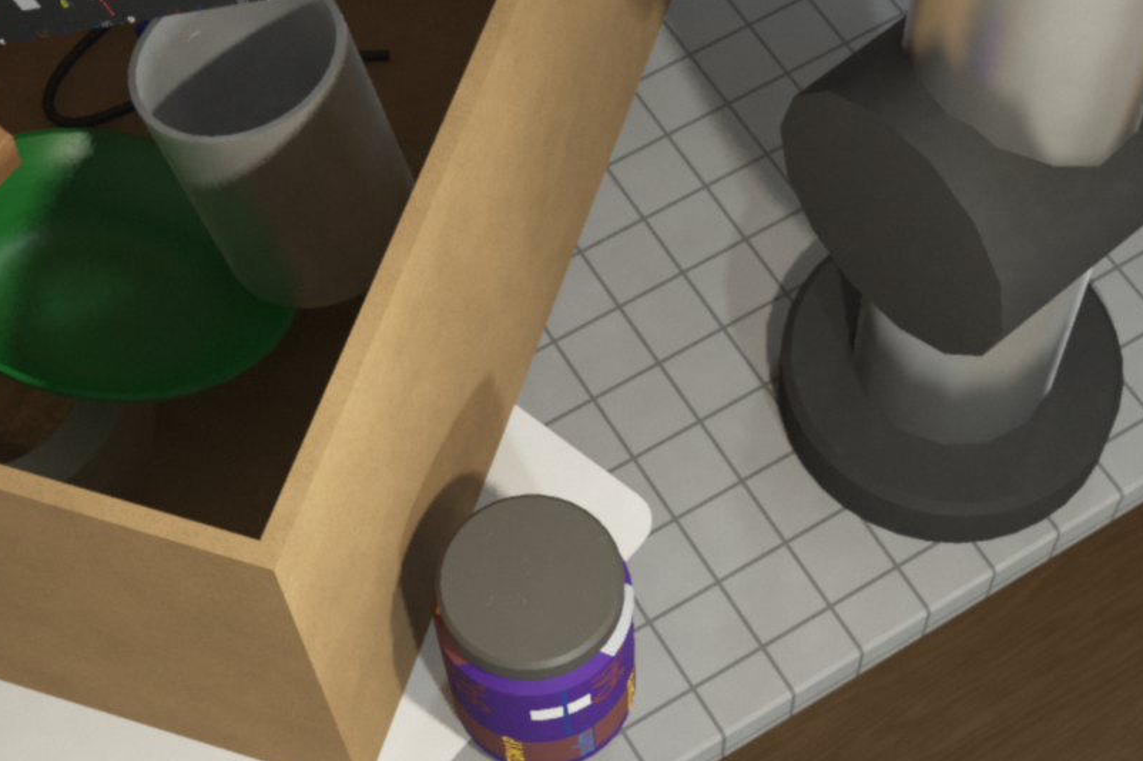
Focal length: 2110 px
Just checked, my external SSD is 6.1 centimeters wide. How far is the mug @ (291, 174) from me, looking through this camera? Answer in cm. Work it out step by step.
Physical size ≈ 8.0 cm
Edges: (184, 187), (380, 101)
Size in the image = √((380 − 184)² + (187 − 101)²) = 214 px
Distance from the camera = focal length × physical size ÷ size in the image = 2110 × 8.0 ÷ 214 = 78.9 cm
